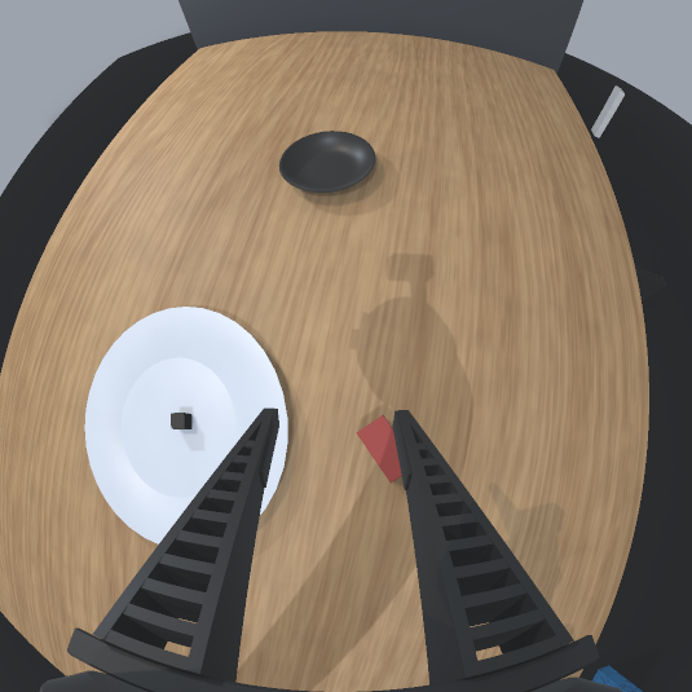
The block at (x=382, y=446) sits 27.1 cm from the camera.
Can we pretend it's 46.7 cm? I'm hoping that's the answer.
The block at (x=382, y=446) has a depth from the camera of 27.1 cm.
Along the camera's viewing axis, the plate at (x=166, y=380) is 32.4 cm out.
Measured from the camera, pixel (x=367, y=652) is 23.4 cm away.
